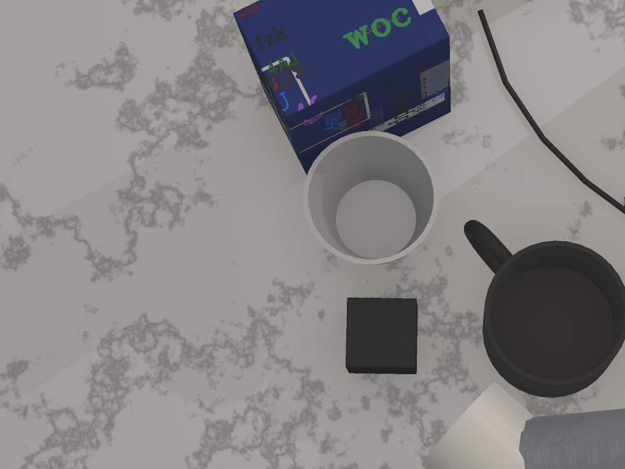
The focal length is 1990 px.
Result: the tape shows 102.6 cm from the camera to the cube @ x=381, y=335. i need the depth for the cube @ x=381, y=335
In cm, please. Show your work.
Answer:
Depth: about 102.6 cm (given)
No estimate is needed, so the answer is 102.6 cm.
